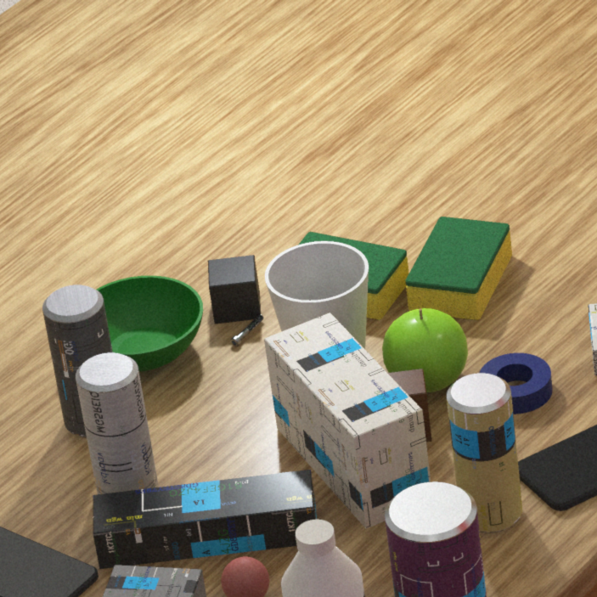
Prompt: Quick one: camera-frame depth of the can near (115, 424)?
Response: 305 cm

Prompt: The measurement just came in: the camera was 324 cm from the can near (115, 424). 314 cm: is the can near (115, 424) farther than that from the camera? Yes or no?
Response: Yes

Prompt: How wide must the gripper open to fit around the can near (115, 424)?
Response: 6 cm

